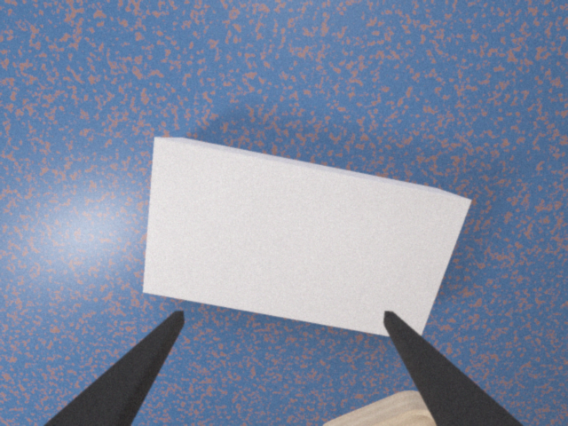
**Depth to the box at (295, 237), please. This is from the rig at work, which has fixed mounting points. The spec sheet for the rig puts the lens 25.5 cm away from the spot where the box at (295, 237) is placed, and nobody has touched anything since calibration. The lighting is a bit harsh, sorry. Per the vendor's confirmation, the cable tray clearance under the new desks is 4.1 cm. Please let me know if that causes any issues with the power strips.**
25.5 cm.

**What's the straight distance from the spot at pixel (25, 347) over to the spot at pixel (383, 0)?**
Roughly 57.2 cm.

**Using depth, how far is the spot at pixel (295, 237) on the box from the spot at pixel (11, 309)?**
Roughly 37.4 cm.

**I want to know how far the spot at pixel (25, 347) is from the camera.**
Roughly 36.5 cm.

